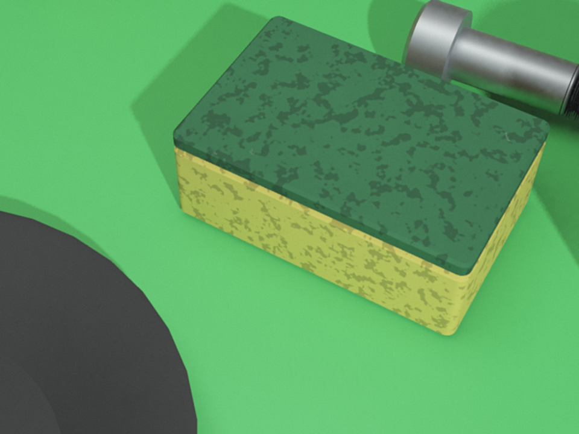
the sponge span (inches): 4.2
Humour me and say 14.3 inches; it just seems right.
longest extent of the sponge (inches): 4.2
